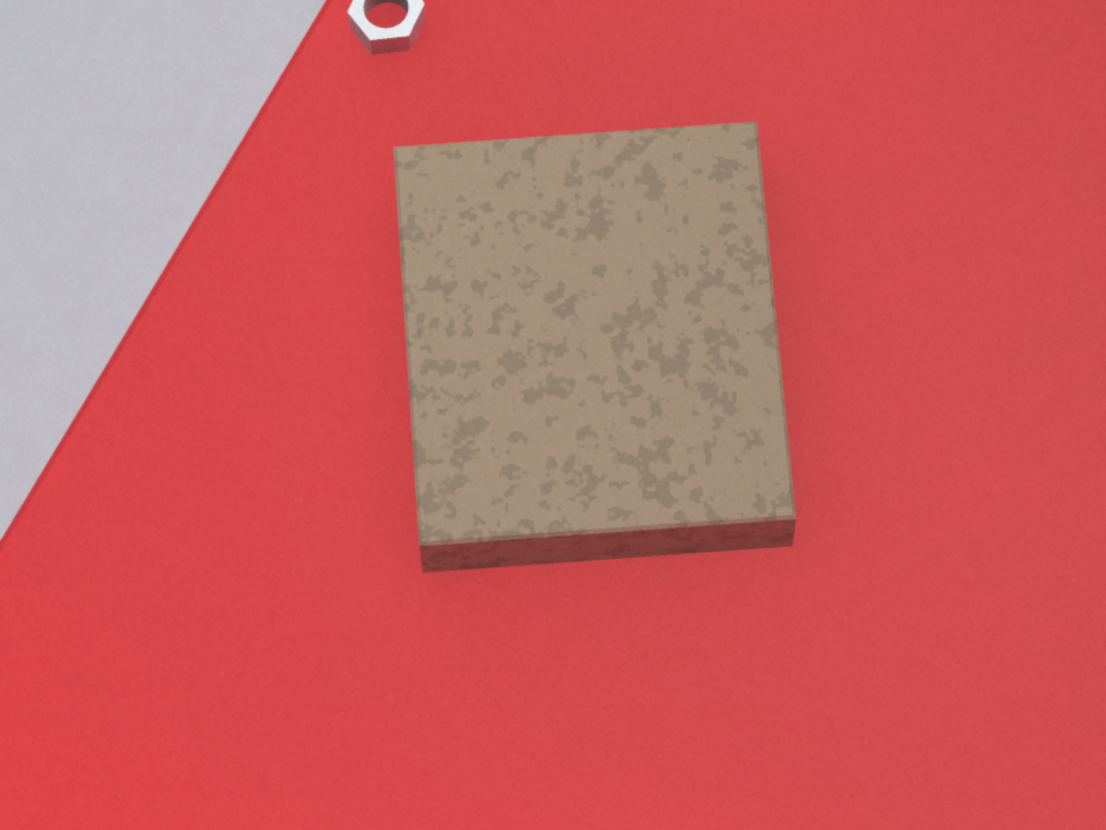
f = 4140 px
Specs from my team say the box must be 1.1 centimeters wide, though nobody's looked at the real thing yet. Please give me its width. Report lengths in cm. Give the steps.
Distance ≈ 94.6 cm
Edge pixels: (408, 359), (776, 333)
Apparent span = √((776 - 408)² + (359 - 333)²) = 369 px
Physical span = distance · apparent span / focal length = 94.6 · 369 / 4140 = 8.4 cm
